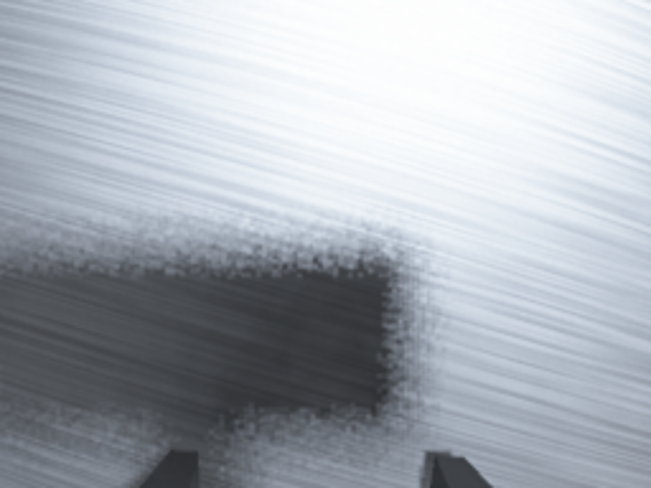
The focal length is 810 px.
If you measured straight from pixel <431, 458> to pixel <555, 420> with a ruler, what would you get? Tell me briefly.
Looks like 29 mm.
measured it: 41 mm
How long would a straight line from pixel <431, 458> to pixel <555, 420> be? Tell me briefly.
Using the given value, 41 mm.
